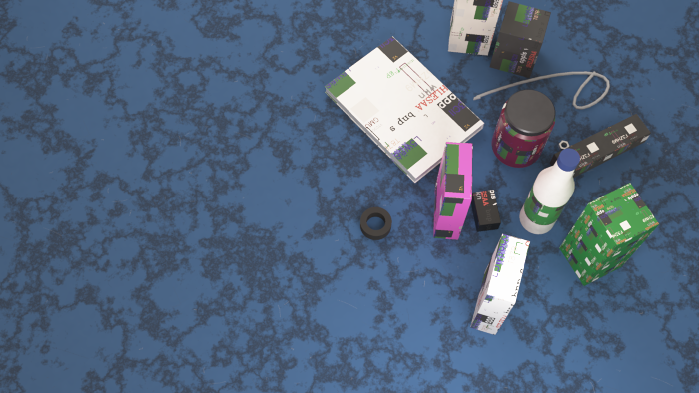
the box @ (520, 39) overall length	0.13 meters.
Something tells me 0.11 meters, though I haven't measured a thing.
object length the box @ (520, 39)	0.13 meters.
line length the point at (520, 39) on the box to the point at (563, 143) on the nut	0.2 meters.
